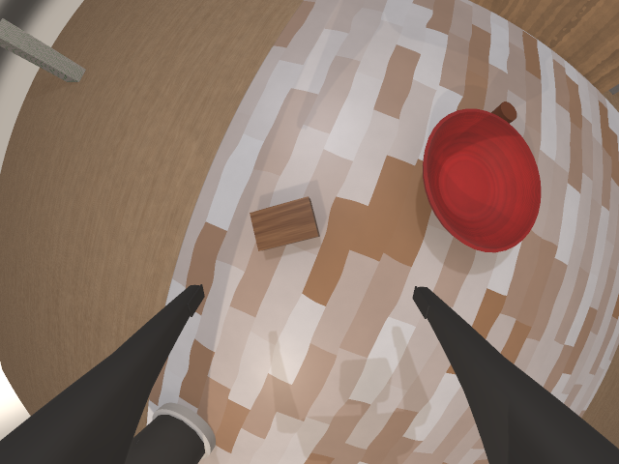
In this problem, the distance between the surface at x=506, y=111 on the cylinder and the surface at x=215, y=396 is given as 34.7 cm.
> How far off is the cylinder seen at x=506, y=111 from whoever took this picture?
The camera is 14.3 cm from the cylinder seen at x=506, y=111.
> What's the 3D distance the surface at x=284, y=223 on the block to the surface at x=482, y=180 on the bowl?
It comes to 15.7 cm.
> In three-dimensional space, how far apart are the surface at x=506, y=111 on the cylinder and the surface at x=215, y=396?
Straight line: 34.7 cm.
